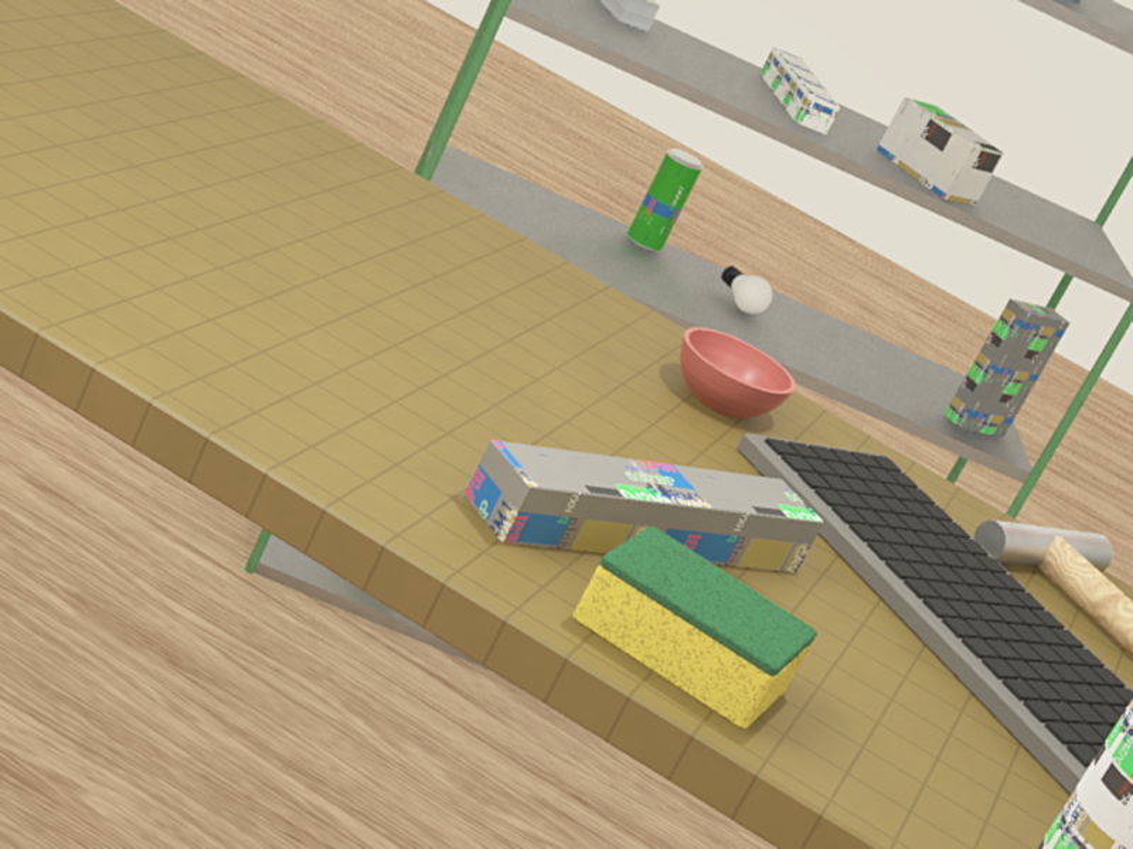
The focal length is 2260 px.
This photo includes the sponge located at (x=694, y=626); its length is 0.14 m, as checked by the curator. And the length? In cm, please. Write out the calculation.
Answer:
Physical size = 14.0 cm, as given
No estimate is needed, so the answer is 14.0 cm.
